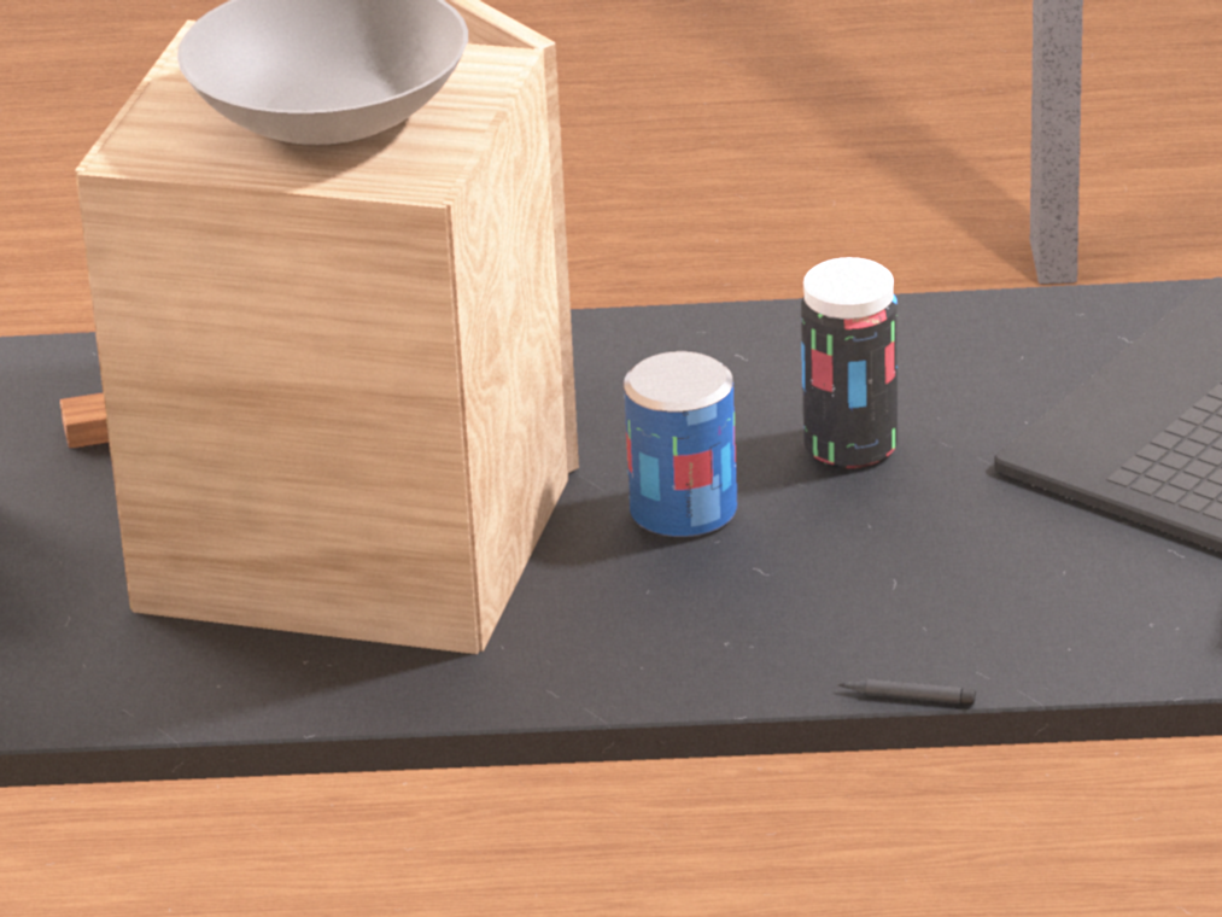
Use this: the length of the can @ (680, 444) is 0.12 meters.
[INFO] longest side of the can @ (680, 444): 0.12 meters
